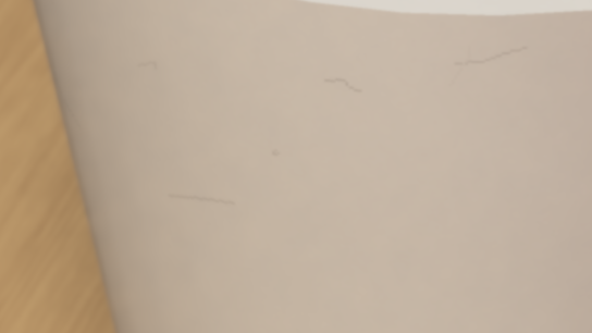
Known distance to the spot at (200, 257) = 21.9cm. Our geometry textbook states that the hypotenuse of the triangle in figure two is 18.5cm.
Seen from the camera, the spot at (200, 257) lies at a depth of 21.9cm.
